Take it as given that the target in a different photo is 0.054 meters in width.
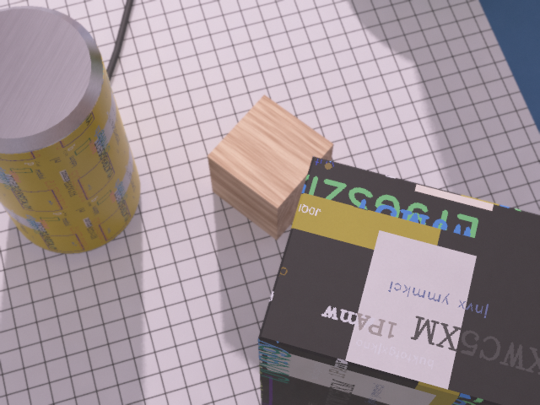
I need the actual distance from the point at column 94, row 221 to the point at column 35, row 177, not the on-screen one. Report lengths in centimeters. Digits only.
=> 6.2
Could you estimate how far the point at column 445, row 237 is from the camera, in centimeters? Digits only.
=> 30
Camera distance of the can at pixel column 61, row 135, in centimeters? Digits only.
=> 35.6
